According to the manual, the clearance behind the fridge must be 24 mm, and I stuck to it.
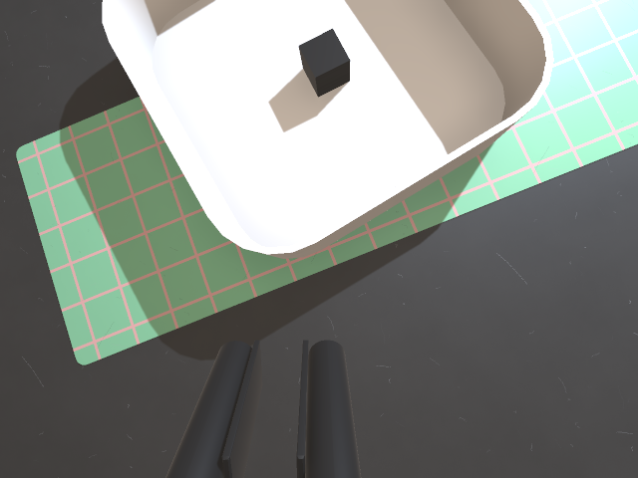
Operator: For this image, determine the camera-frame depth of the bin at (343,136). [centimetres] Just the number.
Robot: 28.9
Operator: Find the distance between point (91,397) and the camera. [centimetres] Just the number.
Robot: 28.5
